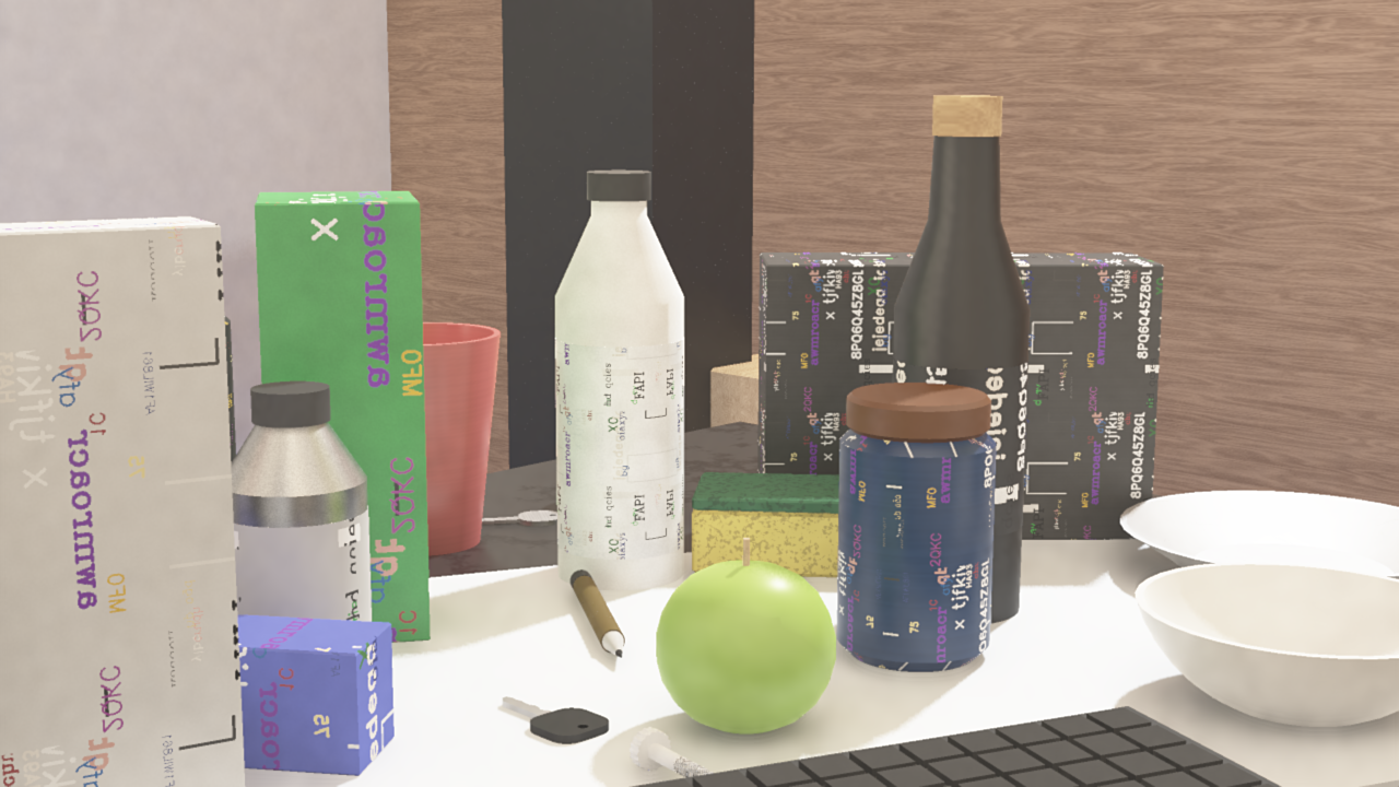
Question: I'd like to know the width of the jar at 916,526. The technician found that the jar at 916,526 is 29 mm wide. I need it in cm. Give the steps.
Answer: Real size = 2.9 cm (as stated)
No estimate is needed, so the answer is 2.9 cm.
